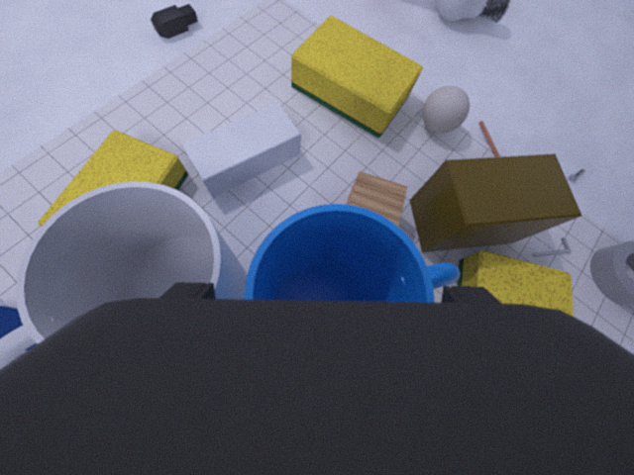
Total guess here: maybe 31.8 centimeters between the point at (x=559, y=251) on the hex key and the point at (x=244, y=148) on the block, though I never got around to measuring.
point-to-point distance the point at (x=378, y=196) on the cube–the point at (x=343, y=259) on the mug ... 5.8 centimeters.
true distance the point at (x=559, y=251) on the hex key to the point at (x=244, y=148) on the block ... 27.8 centimeters.
